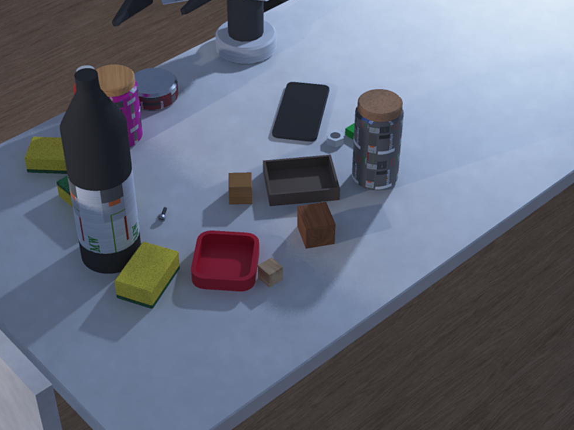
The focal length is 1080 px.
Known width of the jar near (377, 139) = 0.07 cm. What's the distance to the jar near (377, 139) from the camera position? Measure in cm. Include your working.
0.07 cm can't be right, so I'll go by the picture.
Actual size: about 6.8 cm
Edges: (354, 137), (400, 141)
Apparent size = sqrt((400 - 354)^2 + (141 - 137)^2) = 46 px
Distance = focal length * actual size / apparent size = 1080 * 6.8 / 46 = 159.7 cm
